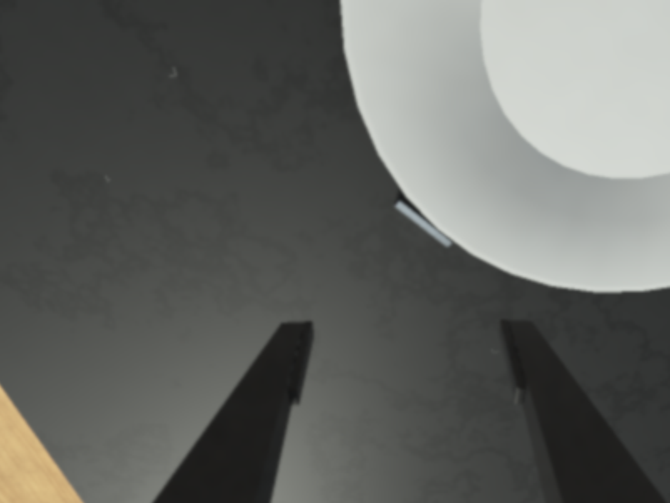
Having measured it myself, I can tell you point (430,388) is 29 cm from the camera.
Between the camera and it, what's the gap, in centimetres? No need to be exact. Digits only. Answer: 29
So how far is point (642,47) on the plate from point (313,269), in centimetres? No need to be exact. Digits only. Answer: 17
